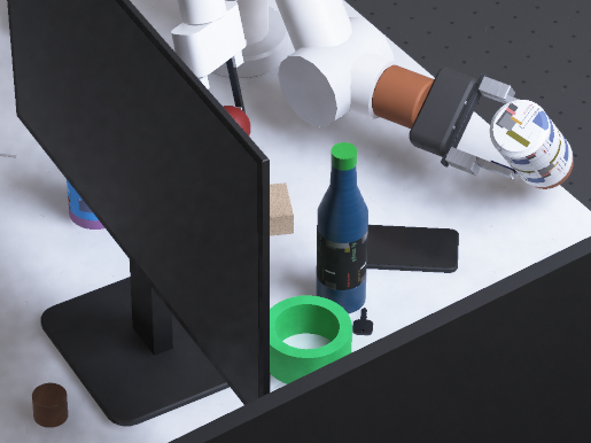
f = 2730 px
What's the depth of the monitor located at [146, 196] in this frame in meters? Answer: around 3.01 meters
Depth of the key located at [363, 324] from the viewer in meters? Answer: around 3.25 meters
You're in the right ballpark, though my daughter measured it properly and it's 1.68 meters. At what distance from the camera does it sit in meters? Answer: 1.68 meters
